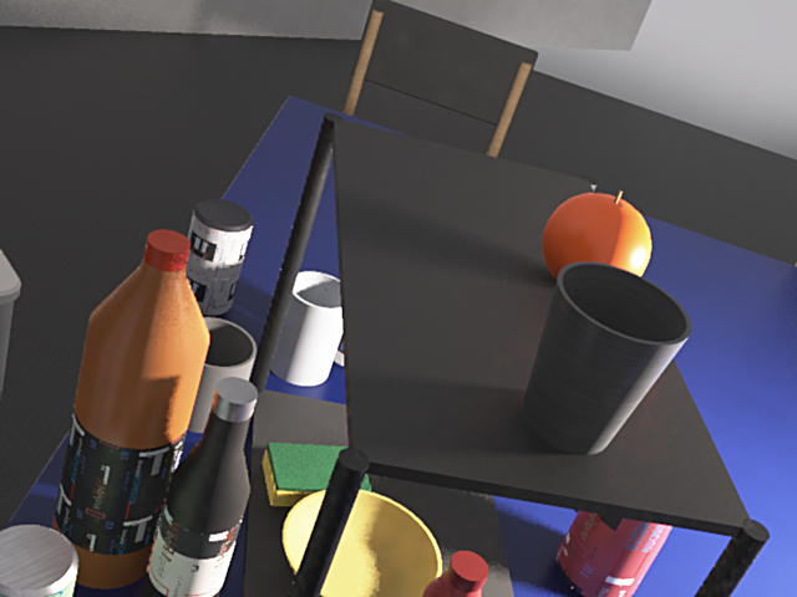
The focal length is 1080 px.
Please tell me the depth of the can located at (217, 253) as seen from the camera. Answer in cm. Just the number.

118.5

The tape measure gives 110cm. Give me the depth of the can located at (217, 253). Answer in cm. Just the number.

110

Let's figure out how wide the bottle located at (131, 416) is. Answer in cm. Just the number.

7.9

